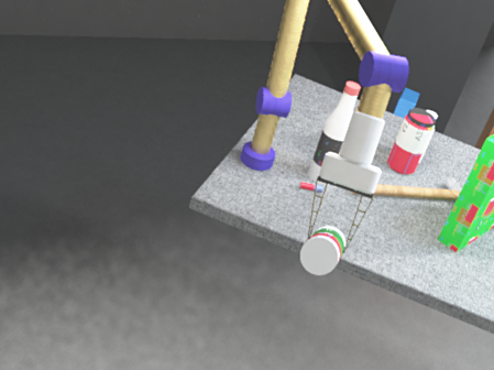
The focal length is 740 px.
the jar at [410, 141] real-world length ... 15.8 cm
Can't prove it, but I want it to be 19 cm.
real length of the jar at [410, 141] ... 15.8 cm
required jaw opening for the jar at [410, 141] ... 6.9 cm
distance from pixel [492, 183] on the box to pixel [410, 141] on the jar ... 30.2 cm
